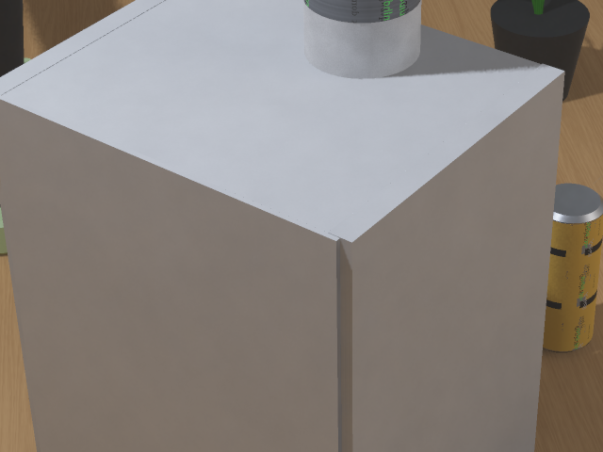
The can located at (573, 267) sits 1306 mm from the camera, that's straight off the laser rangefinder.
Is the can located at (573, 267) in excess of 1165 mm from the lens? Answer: yes
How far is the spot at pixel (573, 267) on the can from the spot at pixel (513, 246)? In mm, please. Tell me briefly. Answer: Straight line: 212 mm.
